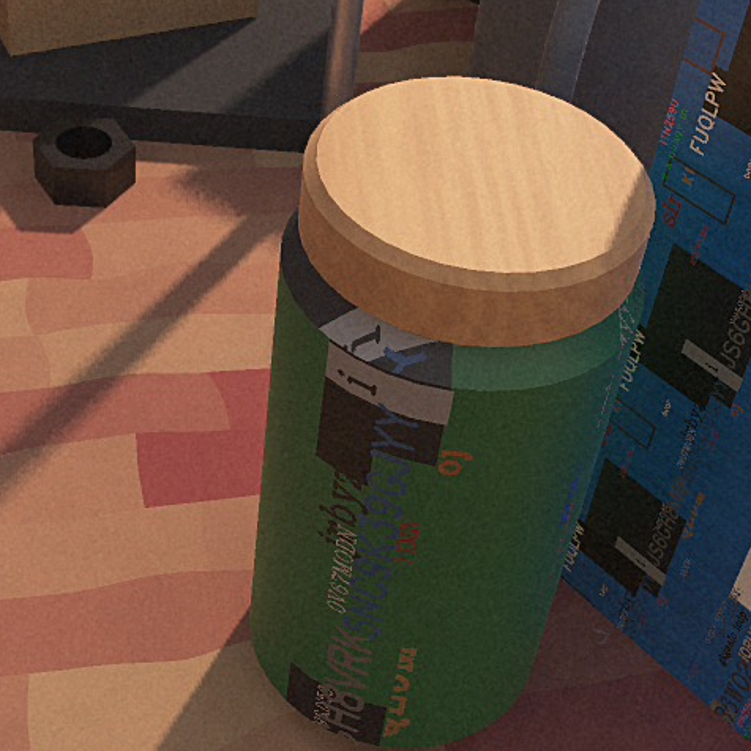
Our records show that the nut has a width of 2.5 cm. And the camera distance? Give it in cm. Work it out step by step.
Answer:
Real size: about 2.5 cm (as stated)
Opposite edges: (33, 162), (134, 162)
Apparent size = 134 - 33 = 101 px
Focal length: about 1480 px
Depth = focal length * real size / apparent size = 1480 * 2.5 / 101 = 36.6 cm
